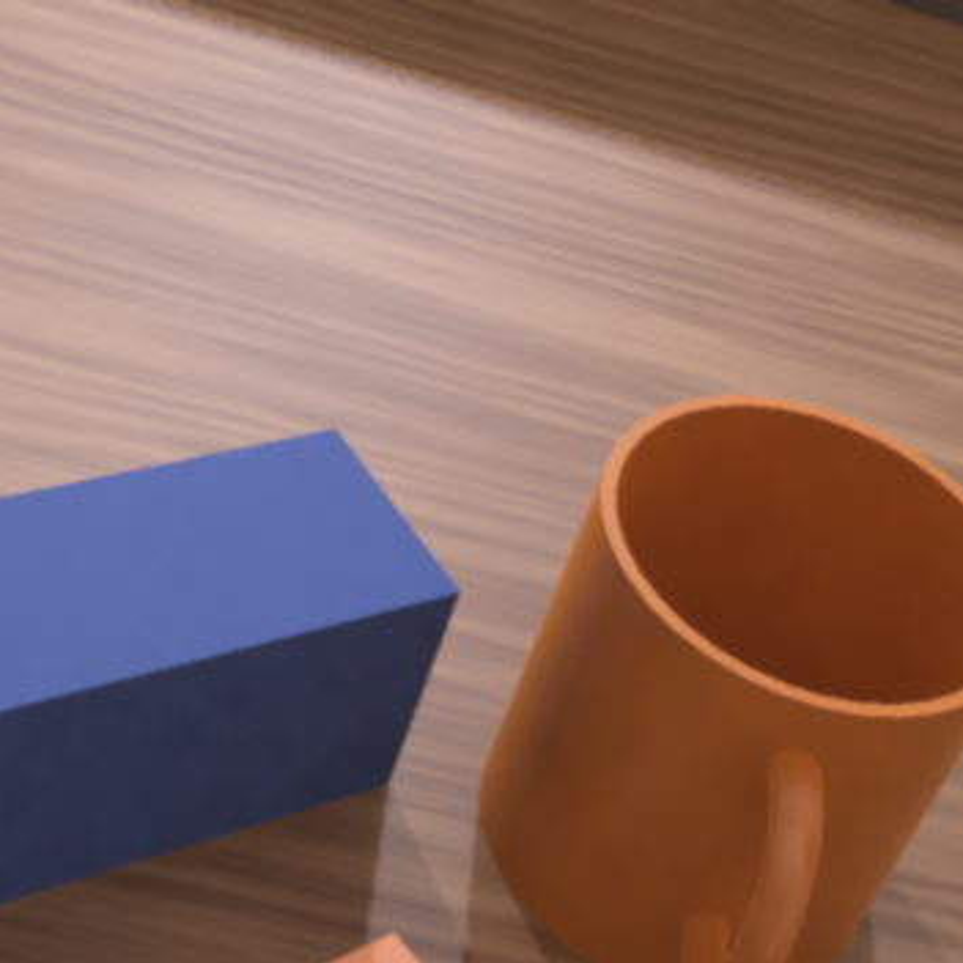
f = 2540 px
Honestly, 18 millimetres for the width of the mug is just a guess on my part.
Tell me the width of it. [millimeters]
87 millimetres.
